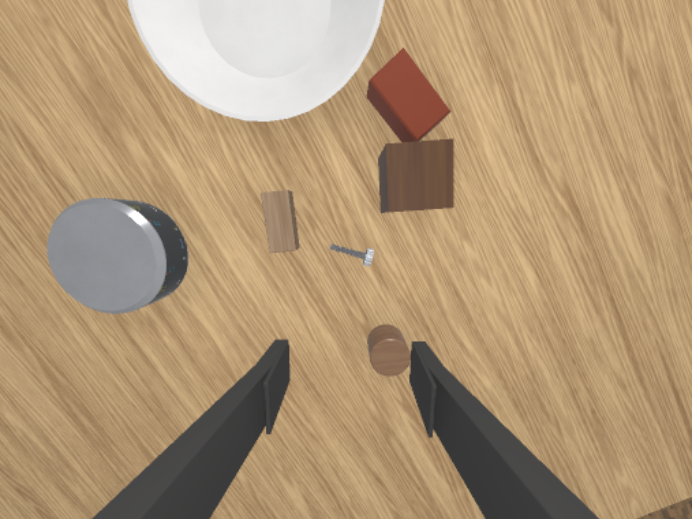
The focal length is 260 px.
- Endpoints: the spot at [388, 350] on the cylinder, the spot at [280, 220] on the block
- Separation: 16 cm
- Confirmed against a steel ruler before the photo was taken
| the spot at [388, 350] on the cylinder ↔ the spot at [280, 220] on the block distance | 16 cm |
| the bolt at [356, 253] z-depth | 25 cm |
